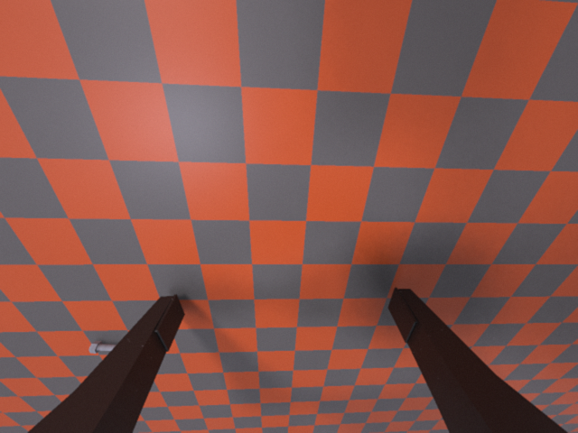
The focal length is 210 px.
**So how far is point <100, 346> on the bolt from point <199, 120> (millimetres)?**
124

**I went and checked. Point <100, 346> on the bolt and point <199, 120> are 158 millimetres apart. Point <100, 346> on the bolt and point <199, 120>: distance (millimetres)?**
158

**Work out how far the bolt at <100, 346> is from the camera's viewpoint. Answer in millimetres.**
135

